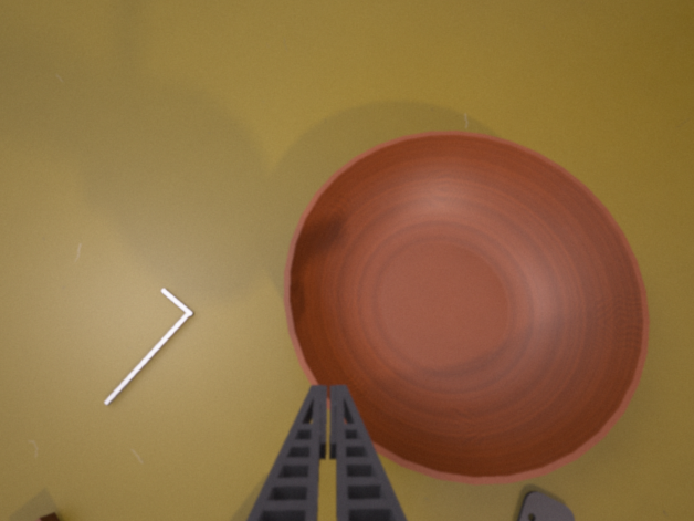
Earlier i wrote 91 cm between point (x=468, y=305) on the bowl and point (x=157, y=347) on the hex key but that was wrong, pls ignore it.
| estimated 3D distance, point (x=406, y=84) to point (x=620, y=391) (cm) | 25 |
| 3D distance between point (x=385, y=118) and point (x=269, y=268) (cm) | 14 |
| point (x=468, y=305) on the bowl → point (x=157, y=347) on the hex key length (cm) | 19 |
